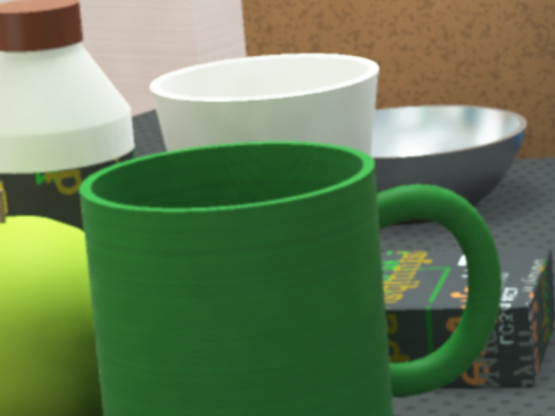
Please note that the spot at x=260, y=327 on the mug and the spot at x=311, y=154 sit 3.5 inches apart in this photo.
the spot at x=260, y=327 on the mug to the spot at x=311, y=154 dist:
3.5 inches.
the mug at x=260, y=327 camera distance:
28.2 inches.
